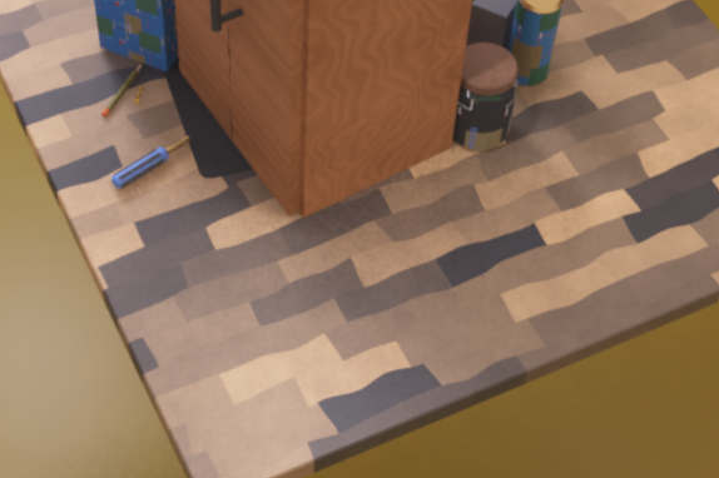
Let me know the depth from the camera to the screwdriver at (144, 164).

1.75 metres

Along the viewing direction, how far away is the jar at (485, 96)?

1.73 metres

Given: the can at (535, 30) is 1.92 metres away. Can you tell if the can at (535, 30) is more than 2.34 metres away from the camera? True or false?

False

